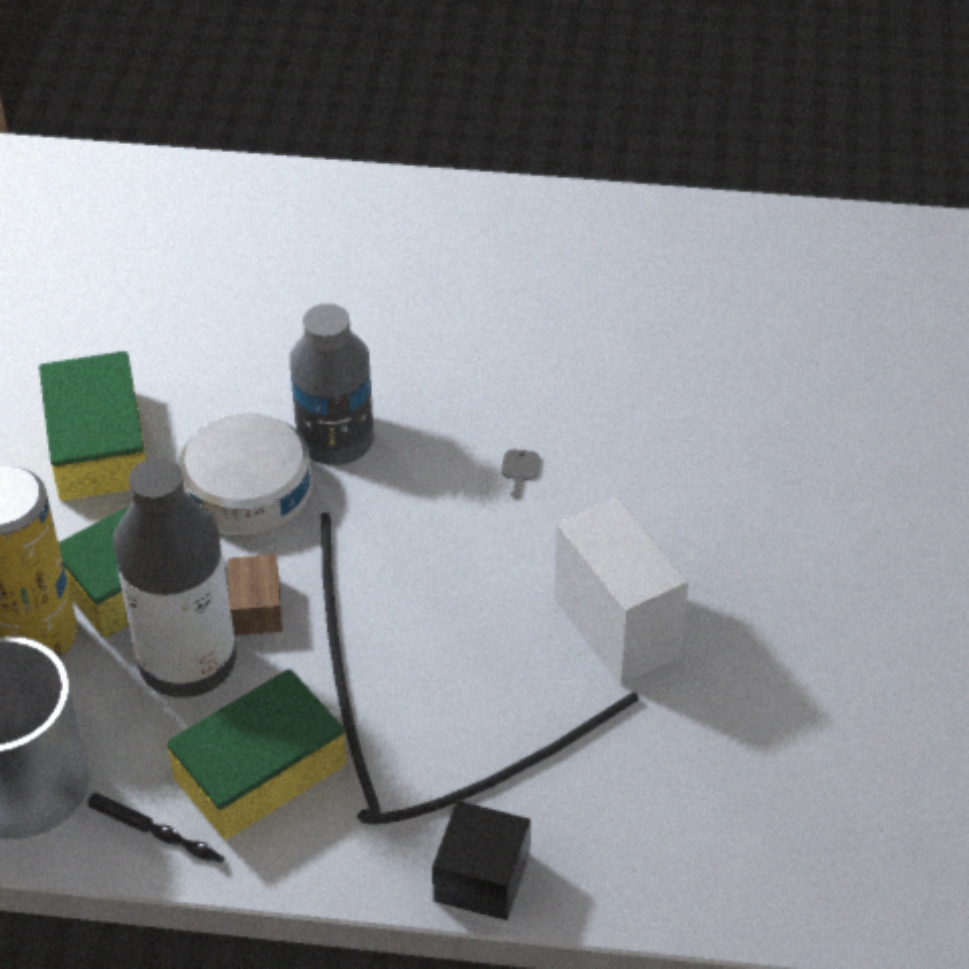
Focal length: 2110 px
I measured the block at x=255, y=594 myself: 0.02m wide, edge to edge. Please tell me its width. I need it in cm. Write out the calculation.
True span = 2.0 cm (your figure)
No estimate is needed, so the answer is 2.0 cm.
